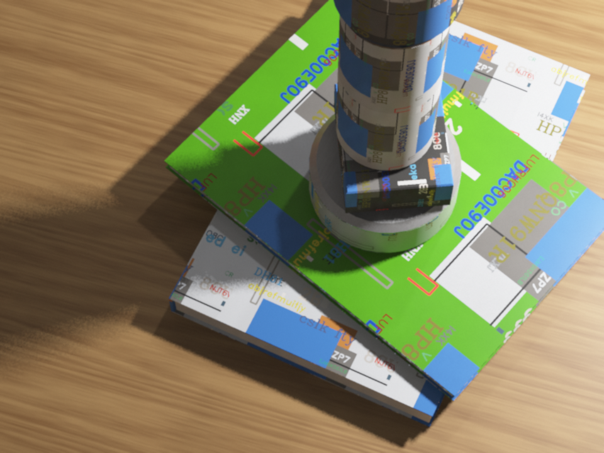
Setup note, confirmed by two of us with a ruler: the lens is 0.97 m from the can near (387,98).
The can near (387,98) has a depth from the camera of 0.97 m.
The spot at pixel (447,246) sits 1.12 m from the camera.
